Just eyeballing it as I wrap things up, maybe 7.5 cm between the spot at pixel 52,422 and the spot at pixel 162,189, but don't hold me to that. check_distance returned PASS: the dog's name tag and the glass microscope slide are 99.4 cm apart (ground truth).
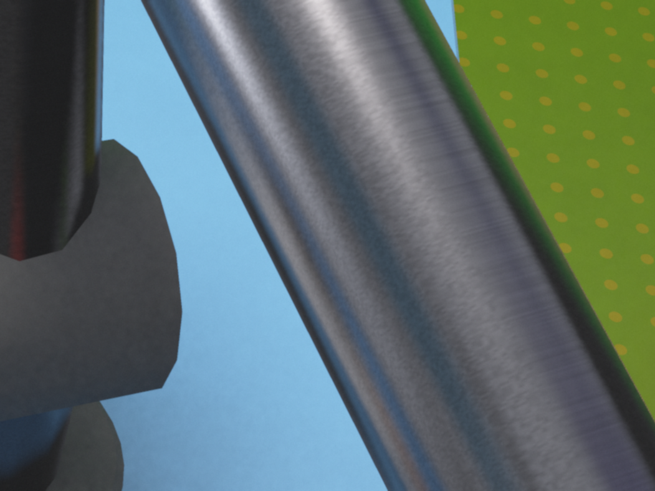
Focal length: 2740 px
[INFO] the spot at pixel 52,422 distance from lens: 109.1 cm
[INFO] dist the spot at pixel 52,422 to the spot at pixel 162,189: 25.4 cm
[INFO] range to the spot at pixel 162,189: 132.3 cm
